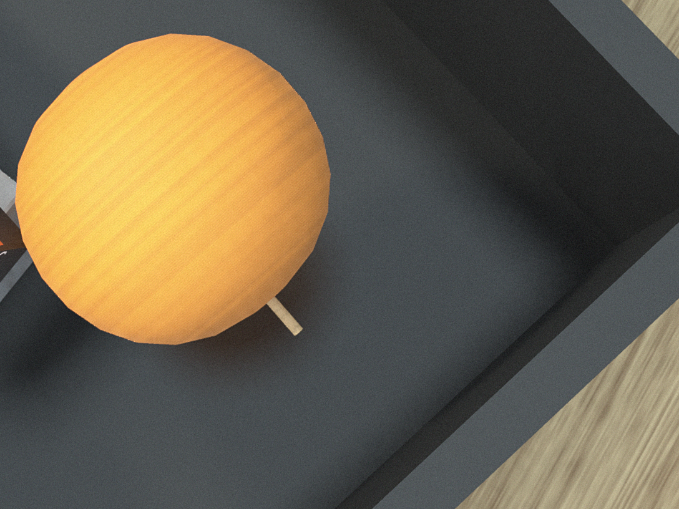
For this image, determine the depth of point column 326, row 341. 426 mm
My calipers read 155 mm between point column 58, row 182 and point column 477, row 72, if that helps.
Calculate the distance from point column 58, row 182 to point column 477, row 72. 155 mm
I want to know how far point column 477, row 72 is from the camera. 411 mm
